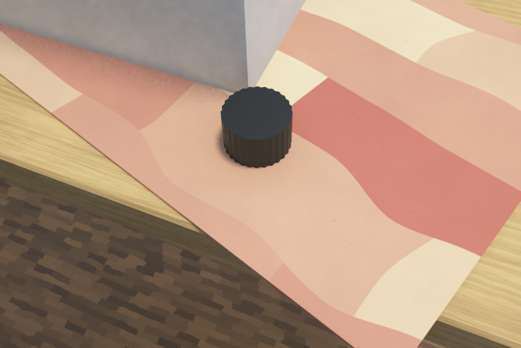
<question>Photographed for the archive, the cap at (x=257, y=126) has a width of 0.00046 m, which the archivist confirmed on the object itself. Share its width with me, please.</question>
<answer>I think there's been a mix-up: it looks like 0.035 m, not 0.00046 m.</answer>
